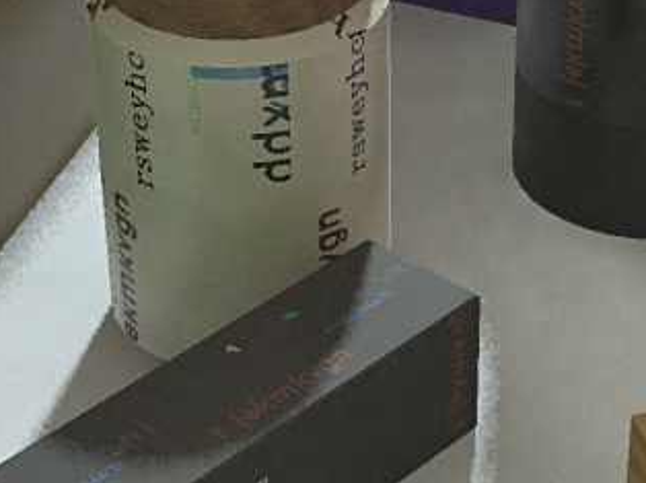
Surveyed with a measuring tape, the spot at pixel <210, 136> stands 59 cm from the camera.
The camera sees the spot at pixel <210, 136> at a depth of 59 cm.
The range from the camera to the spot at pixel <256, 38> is 57.8 cm.
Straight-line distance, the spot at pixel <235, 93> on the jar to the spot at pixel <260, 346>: 6.5 cm.
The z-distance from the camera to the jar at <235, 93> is 58.2 cm.
